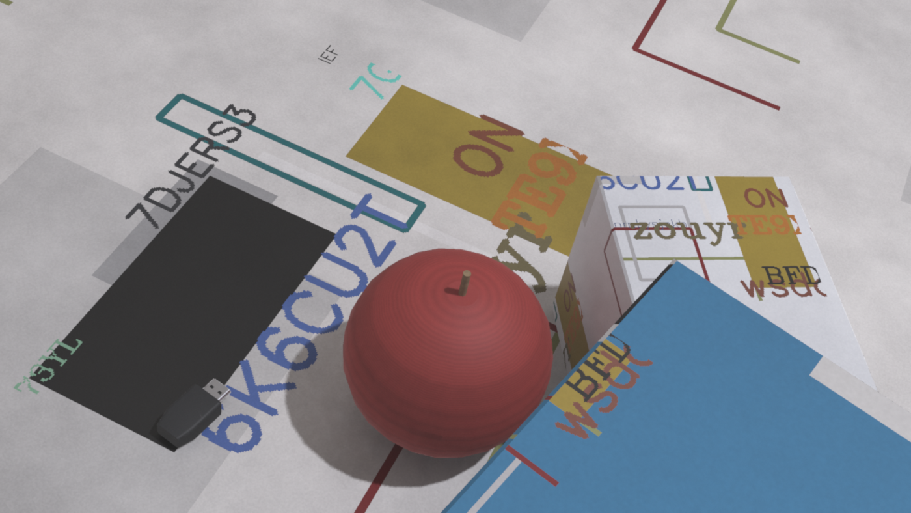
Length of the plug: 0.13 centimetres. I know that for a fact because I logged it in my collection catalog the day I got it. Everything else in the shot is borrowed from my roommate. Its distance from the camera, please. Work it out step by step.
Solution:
0.13 centimetres can't be right, so I'll go by the picture.
Physical size ~ 2.8 cm
Edges: (165, 438), (222, 384)
Apparent size = sqrt((222 - 165)**2 + (438 - 384)**2) = 79 px
Focal length ~ 1200 px
Distance from the camera = focal length * physical size / apparent size = 1200 * 2.8 / 79 = 42.5 cm
